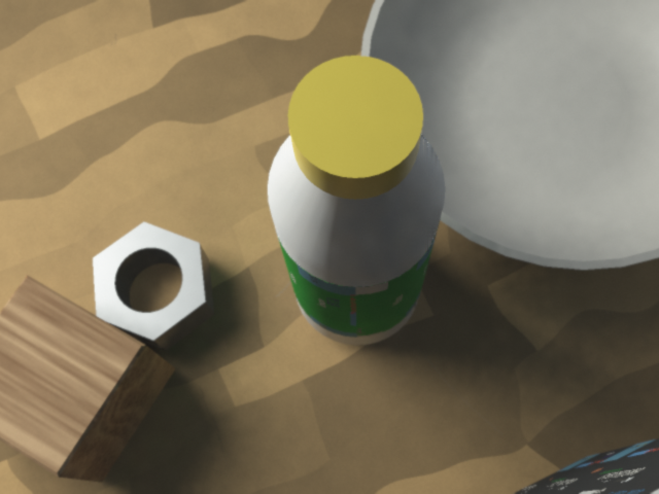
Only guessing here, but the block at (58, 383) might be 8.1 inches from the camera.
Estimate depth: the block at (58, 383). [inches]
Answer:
It's roughly 10.5 inches from the lens.
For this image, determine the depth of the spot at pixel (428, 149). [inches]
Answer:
8.6 inches, roughly.
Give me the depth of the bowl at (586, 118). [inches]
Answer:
13.1 inches.
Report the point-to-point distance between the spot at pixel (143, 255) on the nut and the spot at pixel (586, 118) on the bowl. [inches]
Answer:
About 7.2 inches apart.
